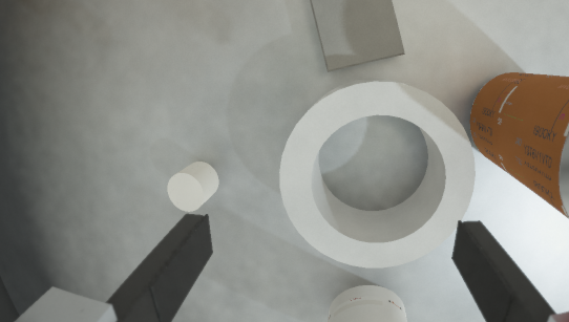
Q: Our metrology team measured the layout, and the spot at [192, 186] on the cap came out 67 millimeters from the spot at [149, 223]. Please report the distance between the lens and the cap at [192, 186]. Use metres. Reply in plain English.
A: Depth: 0.185 m.
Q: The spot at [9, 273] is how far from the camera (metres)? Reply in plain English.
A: That's 0.291 m.
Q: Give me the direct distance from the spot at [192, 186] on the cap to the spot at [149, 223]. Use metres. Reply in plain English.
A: It comes to 0.067 m.
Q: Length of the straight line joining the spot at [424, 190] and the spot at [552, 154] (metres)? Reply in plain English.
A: Straight line: 0.091 m.
